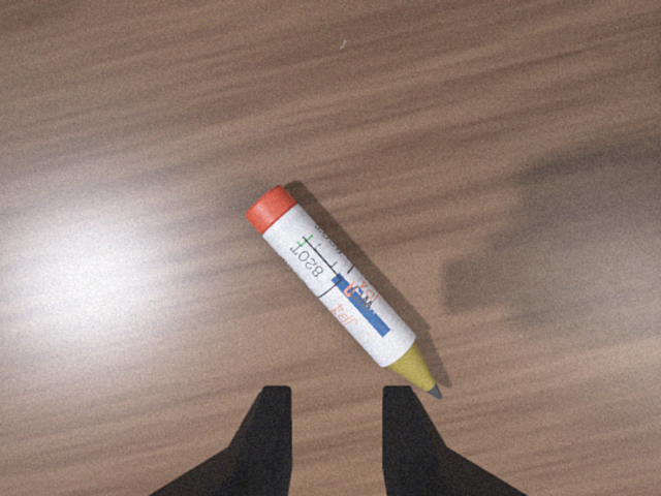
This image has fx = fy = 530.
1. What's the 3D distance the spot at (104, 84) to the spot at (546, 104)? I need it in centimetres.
roughly 17.1 centimetres
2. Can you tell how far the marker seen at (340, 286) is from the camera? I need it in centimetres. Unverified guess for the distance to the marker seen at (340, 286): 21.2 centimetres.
roughly 19.5 centimetres
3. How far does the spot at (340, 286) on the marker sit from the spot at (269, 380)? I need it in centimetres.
roughly 5.4 centimetres
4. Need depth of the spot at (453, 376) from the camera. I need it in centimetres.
roughly 21.6 centimetres
